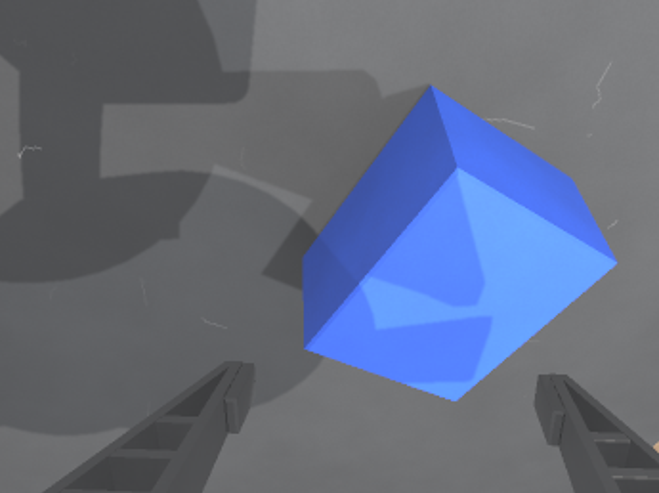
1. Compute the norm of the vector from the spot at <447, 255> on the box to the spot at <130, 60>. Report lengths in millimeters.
Roughly 84 millimeters.
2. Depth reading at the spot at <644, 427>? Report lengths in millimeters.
About 260 millimeters.
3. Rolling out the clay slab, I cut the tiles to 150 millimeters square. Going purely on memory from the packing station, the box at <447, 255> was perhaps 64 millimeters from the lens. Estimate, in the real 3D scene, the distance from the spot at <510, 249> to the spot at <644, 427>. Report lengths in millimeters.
I'd say 179 millimeters.
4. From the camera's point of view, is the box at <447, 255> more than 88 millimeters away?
Yes
